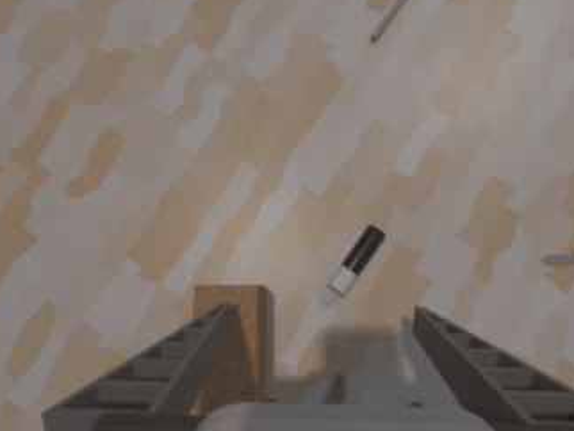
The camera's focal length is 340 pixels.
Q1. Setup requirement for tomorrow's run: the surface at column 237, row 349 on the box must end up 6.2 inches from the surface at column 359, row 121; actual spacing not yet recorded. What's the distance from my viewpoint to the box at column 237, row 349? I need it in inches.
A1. Estimated at 7 inches.

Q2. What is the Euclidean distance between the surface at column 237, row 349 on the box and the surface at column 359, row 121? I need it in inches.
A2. It comes to 7.1 inches.

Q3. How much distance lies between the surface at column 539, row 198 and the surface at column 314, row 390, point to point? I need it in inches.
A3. Close to 8.2 inches.

